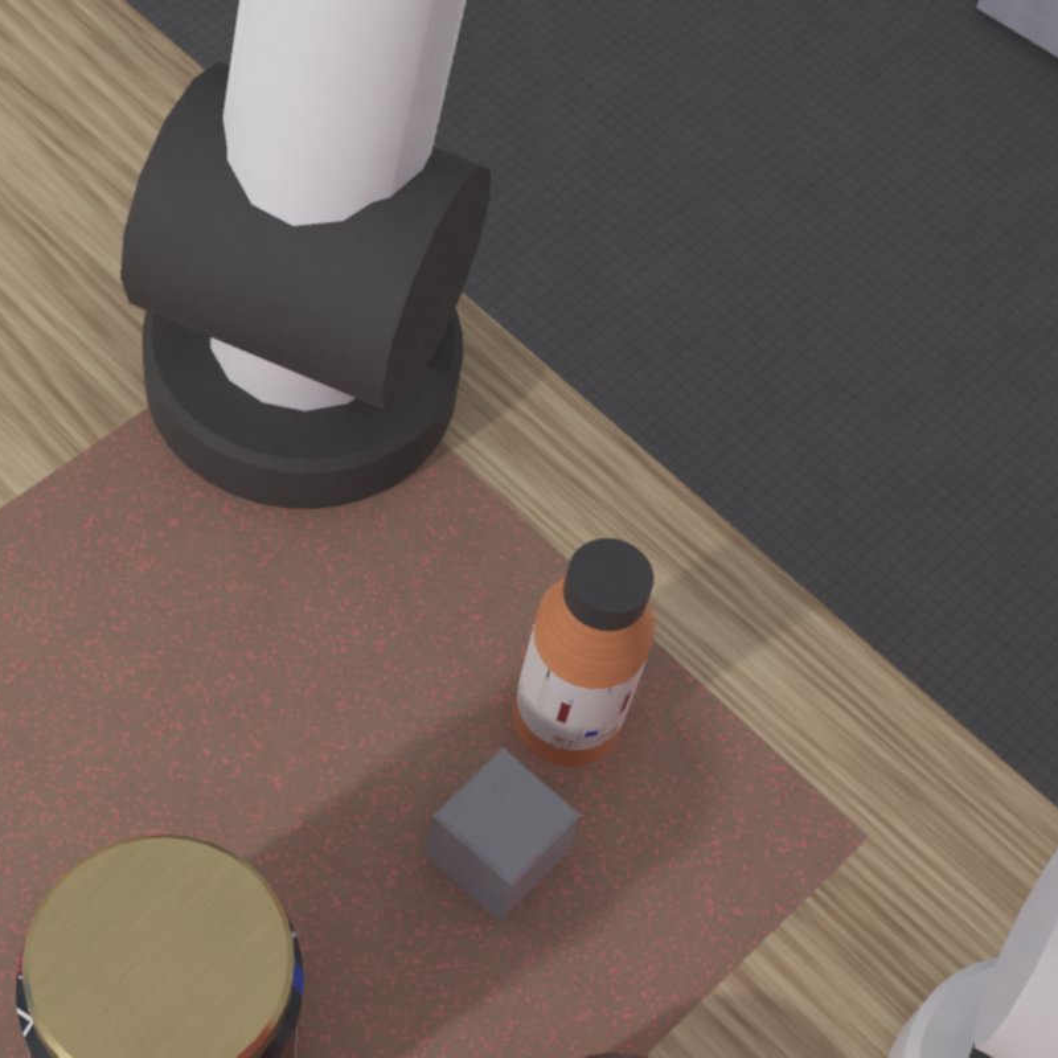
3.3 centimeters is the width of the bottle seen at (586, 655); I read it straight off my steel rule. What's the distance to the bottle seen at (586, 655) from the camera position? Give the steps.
Actual span = 3.3 cm (given)
Endpoints: (531, 633), (642, 670)
Span in pixels = √((642 - 531)² + (670 - 633)²) = 117 px
Focal length ≈ 2070 px
Depth = focal length × actual span / span in pixels = 2070 × 3.3 / 117 = 58.4 cm
